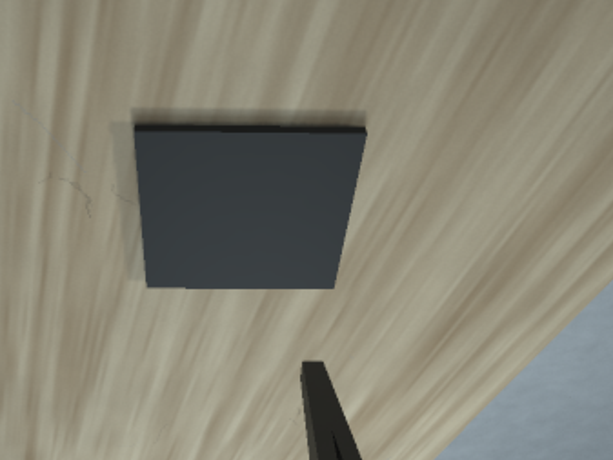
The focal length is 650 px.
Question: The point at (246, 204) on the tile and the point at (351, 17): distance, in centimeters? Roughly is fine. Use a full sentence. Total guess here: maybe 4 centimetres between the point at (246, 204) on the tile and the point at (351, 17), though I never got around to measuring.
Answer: The 3D distance between the point at (246, 204) on the tile and the point at (351, 17) comes to 6 centimetres.

